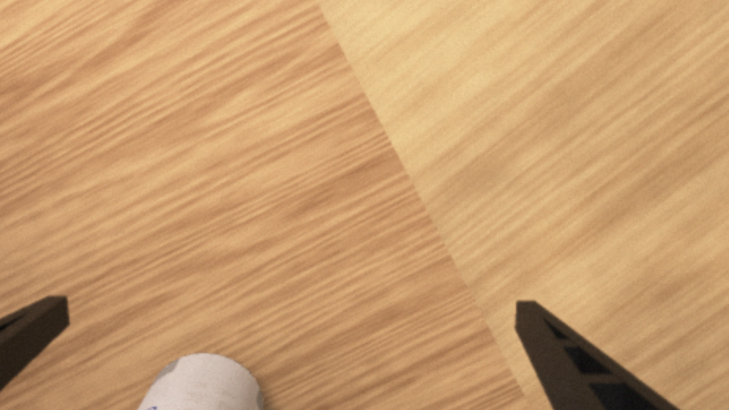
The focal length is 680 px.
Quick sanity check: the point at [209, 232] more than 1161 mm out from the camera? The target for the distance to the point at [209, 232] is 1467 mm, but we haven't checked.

no

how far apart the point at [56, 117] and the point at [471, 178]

It comes to 179 mm.

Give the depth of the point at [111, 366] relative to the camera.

Somewhere near 320 mm.

